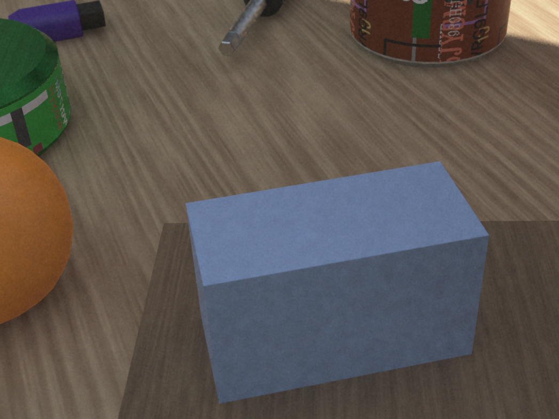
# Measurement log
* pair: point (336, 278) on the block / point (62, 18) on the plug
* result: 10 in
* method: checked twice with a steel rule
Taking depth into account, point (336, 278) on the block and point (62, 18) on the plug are 10 in apart.
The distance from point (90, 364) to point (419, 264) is 4 in.
